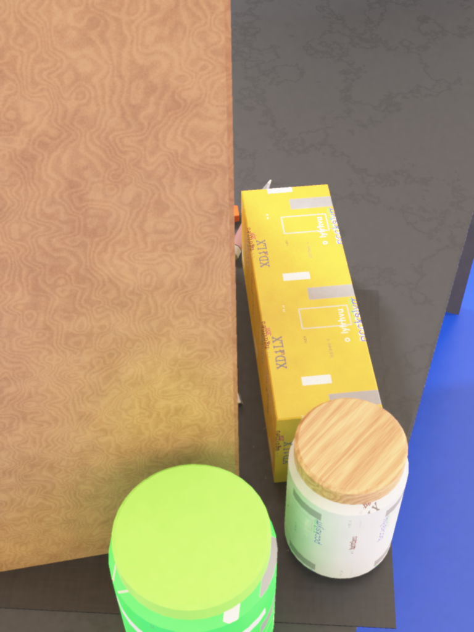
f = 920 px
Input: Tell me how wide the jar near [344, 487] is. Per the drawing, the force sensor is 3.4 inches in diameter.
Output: The jar near [344, 487] measures 2.5 inches across.
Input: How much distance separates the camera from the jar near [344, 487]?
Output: The camera sees the jar near [344, 487] at a depth of 18.9 inches.
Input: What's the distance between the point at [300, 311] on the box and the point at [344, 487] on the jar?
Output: Between the point at [300, 311] on the box and the point at [344, 487] on the jar, the distance is 5.9 inches.
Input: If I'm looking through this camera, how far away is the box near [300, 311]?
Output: The box near [300, 311] sits 23.6 inches from the camera.
